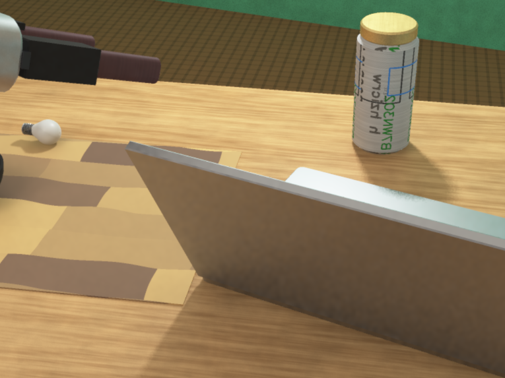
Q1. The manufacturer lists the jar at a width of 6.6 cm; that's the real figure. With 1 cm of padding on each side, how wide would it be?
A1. 8.6 cm

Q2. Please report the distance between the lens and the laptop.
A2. 58.1 cm

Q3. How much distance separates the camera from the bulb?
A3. 94.5 cm

